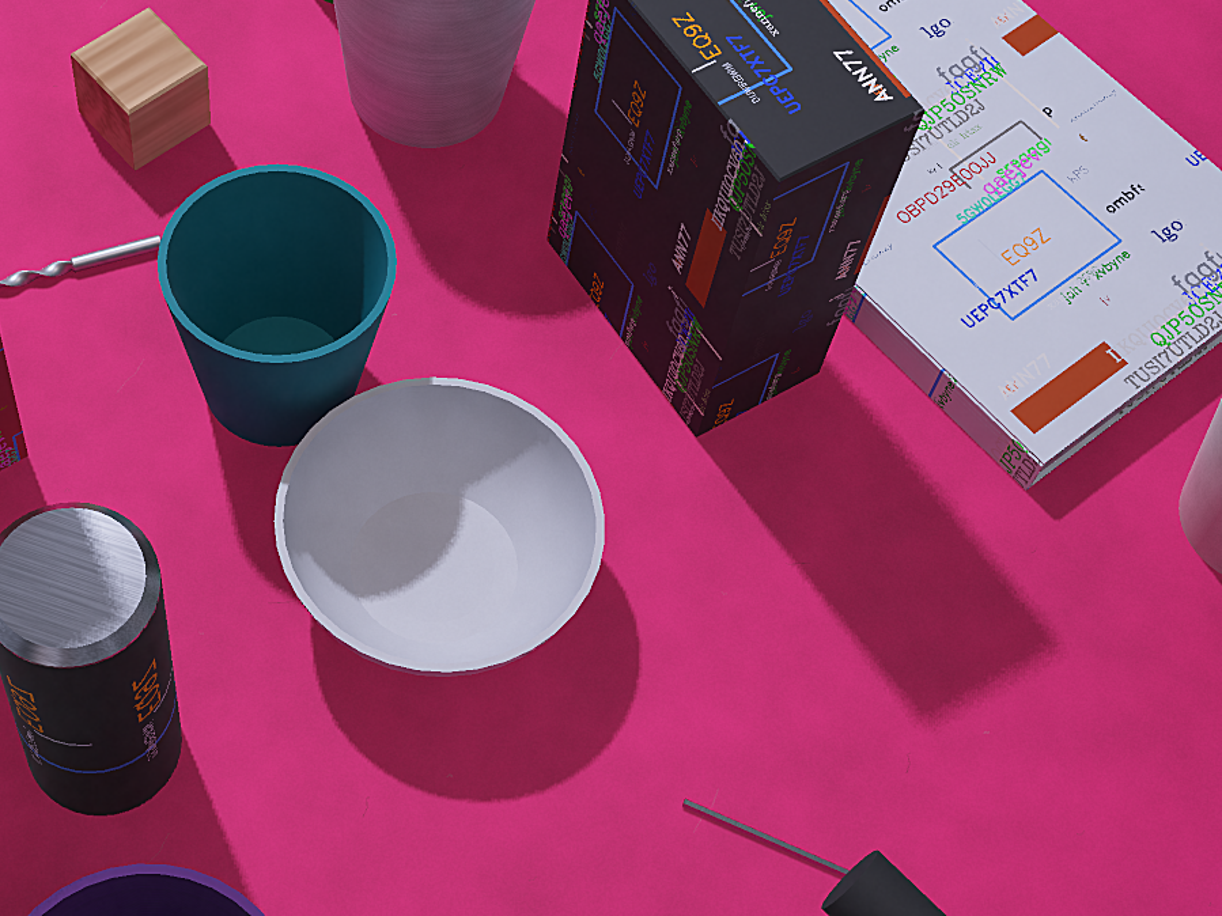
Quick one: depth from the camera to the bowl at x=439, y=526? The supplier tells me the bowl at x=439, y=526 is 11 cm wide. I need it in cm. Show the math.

Actual span ≈ 11.0 cm, as given
Opposite edges: (327, 414), (549, 636)
Apparent span = √((549 − 327)² + (636 − 414)²) = 314 px
Focal length ≈ 2140 px
Distance = focal length × actual span / apparent span = 2140 × 11.0 / 314 = 75.0 cm
